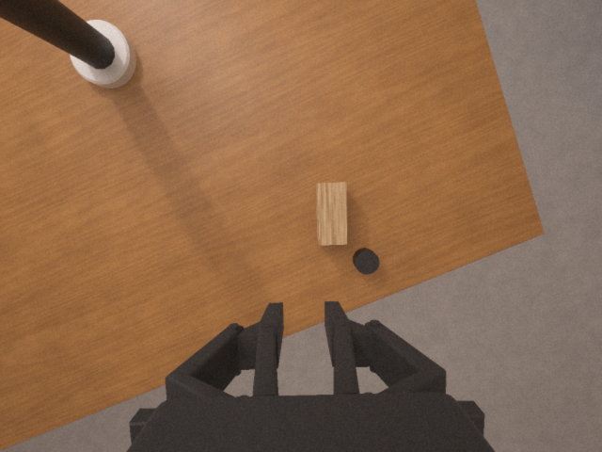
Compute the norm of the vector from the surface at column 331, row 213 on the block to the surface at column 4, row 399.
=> 700mm
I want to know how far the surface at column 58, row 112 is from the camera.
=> 437mm
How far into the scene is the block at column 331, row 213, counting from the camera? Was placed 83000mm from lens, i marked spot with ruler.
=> 83000mm can't be right. It looks like about 418mm.
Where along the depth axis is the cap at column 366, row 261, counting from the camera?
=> 453mm
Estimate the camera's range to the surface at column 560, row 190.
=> 1161mm
